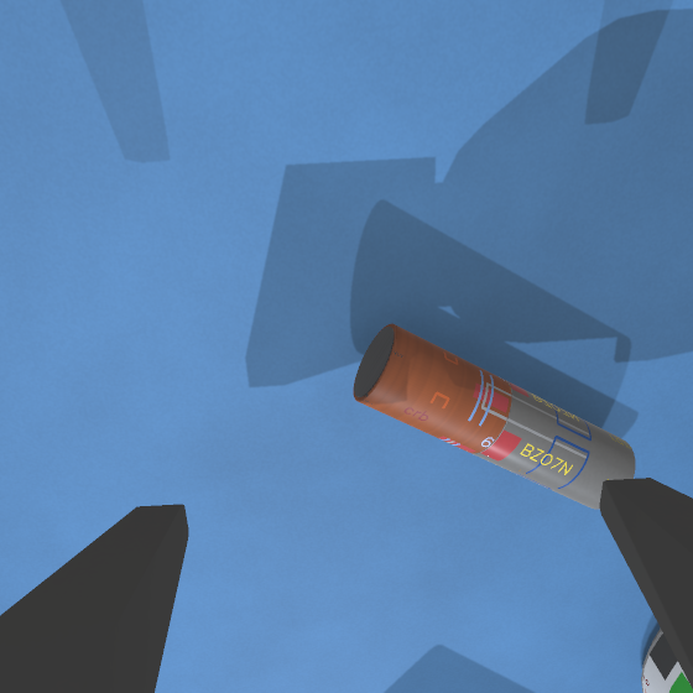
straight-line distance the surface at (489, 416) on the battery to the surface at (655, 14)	8.3cm.
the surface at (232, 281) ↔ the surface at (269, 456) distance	4.5cm.
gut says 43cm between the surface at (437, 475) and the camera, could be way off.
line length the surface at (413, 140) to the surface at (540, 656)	15.7cm.
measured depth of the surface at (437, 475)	14.8cm.
